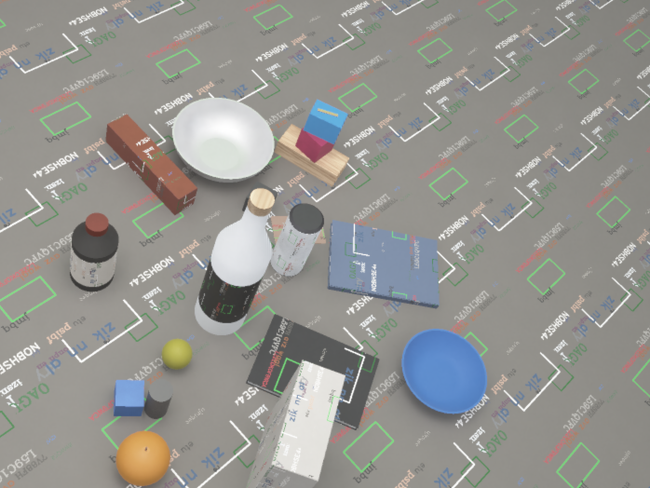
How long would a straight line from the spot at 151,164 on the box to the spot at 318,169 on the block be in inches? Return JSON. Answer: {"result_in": 11.2}
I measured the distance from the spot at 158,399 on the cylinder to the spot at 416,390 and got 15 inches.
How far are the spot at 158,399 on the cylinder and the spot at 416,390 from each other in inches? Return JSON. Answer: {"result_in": 15}
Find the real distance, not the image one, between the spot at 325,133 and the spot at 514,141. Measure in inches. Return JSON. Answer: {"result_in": 16.9}
